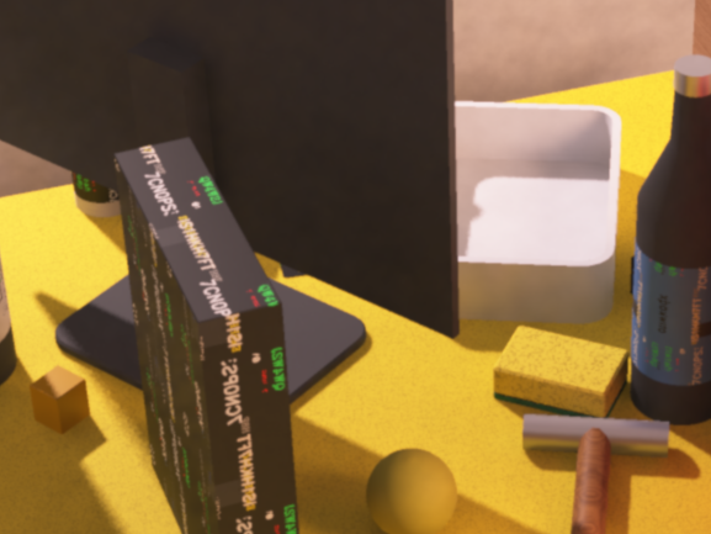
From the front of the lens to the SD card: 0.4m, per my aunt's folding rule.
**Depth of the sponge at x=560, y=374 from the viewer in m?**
About 1.8m

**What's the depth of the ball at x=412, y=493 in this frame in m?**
About 1.6m

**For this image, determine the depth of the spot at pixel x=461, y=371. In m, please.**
About 1.8m

